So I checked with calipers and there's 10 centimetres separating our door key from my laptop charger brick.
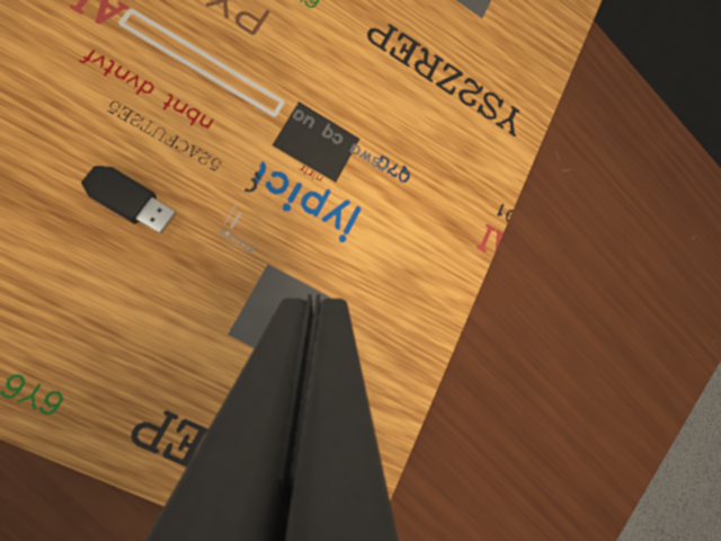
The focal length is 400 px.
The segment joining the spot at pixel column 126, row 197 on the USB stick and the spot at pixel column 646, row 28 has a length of 168.7 centimetres.
